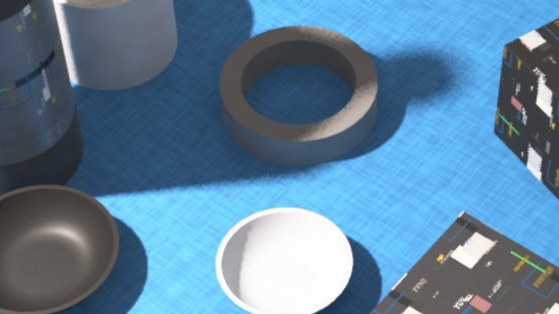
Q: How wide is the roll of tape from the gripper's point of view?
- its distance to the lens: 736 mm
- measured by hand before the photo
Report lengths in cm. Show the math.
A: Depth = 73.6 cm, as given
Edge pixels: (220, 92), (376, 98)
Apparent size = √((376 − 220)² + (98 − 92)²) = 156 px
Focal length ≈ 1450 px
Real size = depth × apparent size ÷ focal length = 73.6 × 156 ÷ 1450 = 7.9 cm
